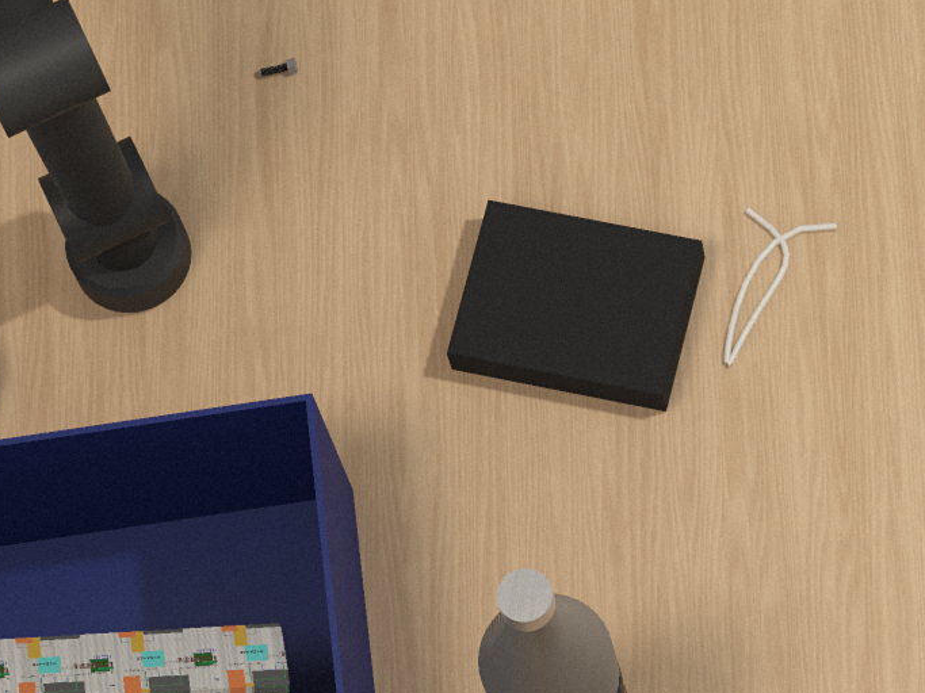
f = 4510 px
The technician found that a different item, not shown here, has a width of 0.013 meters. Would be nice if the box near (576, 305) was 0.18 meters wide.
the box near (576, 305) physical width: 0.14 meters
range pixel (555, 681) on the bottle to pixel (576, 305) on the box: 0.35 meters
